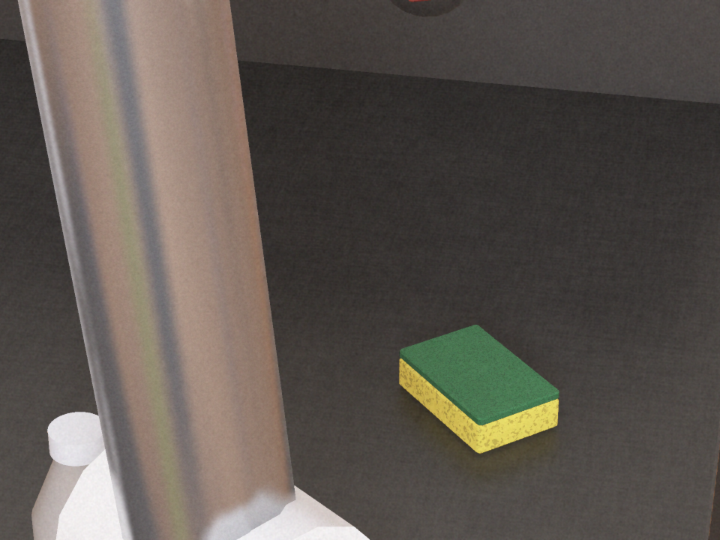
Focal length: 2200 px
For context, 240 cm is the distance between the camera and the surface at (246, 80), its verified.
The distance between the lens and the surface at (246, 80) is 240 cm.
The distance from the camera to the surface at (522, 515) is 171.9 cm.
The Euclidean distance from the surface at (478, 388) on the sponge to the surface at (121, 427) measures 69.9 cm.
